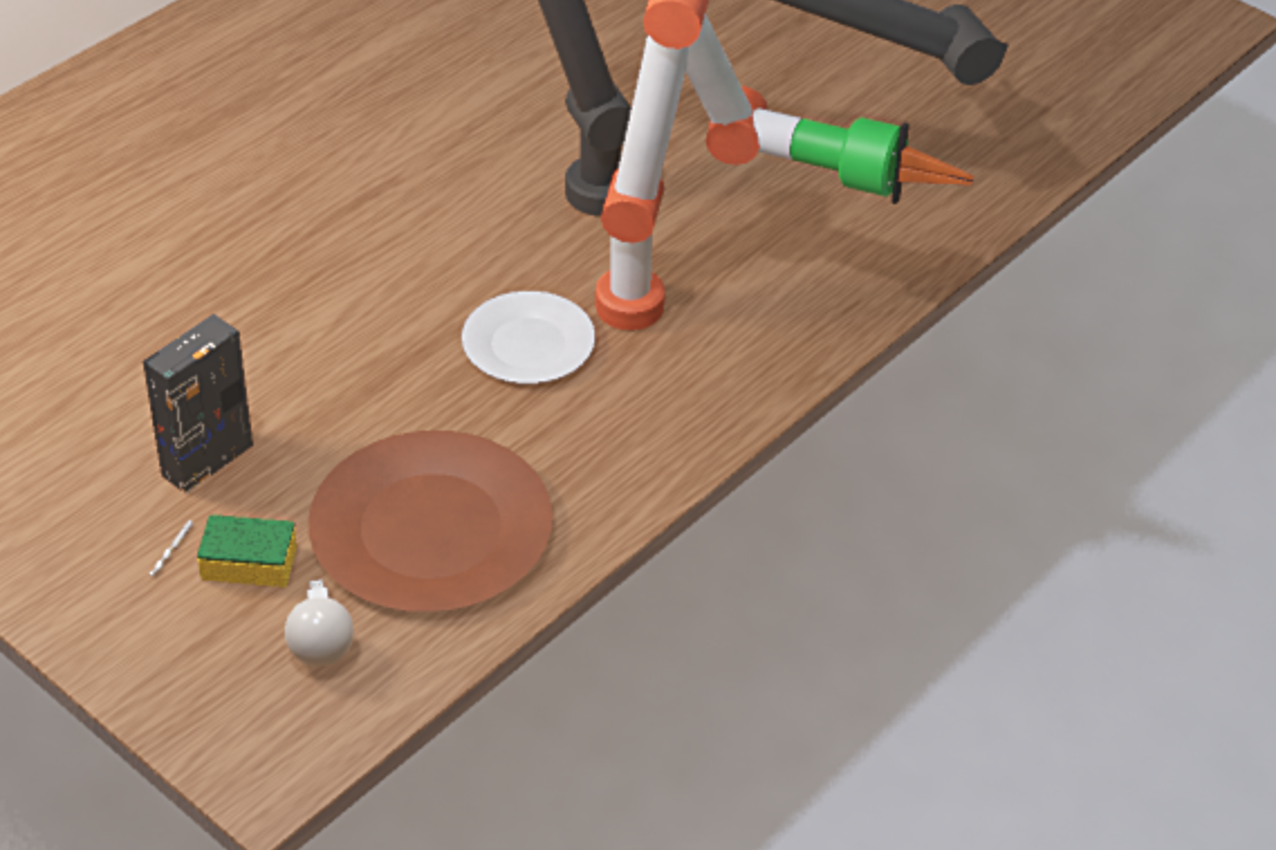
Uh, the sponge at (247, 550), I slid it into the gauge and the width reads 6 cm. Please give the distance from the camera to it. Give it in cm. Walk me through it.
True size = 6.0 cm (given)
Edges: (244, 581), (249, 518)
Apparent size = sqrt((249 - 244)**2 + (581 - 518)**2) = 63 px
Focal length ~ 2390 px
Depth = focal length * true size / apparent size = 2390 * 6.0 / 63 = 227.6 cm
